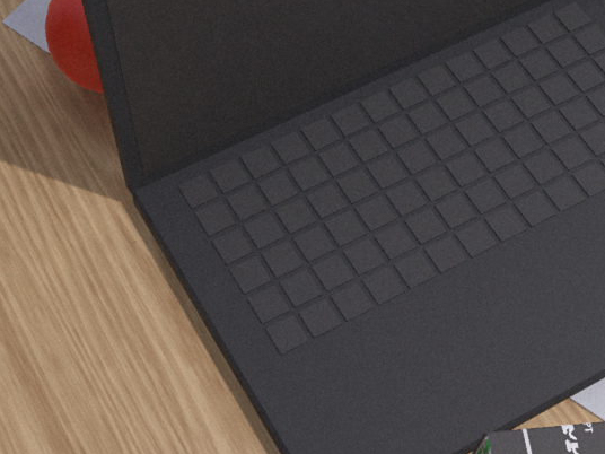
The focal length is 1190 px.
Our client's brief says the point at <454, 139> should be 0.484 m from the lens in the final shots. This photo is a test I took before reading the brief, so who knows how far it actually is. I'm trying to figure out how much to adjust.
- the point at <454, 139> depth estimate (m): 0.658
